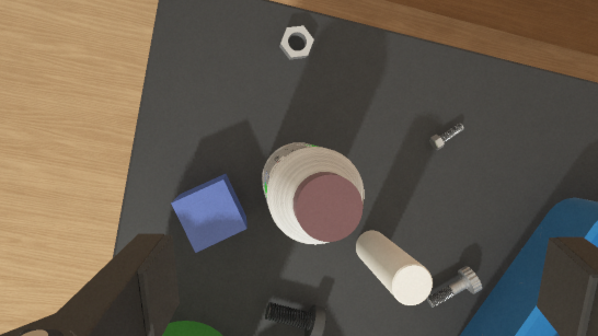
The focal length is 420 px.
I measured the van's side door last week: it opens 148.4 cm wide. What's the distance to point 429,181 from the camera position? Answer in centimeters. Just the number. 30.2
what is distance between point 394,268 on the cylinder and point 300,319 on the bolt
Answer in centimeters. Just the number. 8.7
